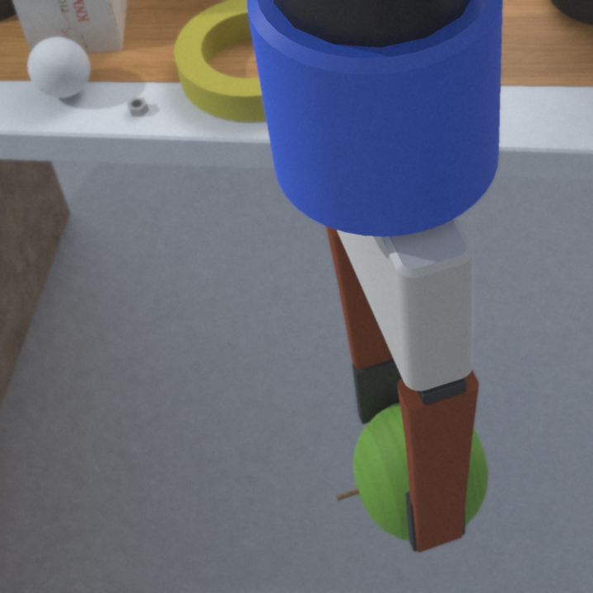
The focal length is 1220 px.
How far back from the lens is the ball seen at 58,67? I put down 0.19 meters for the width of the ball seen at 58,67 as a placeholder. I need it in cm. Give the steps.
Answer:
True size ≈ 4.1 cm
Edges: (28, 67), (89, 67)
Size in the image = 89 − 28 = 61 px
Distance = focal length × true size / size in the image = 1220 × 4.1 / 61 = 82.0 cm
